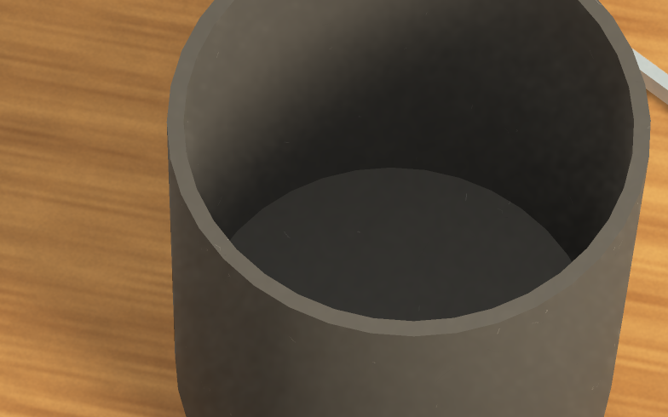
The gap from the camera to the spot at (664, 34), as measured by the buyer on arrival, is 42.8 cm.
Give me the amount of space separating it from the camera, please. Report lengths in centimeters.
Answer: 42.8 centimeters
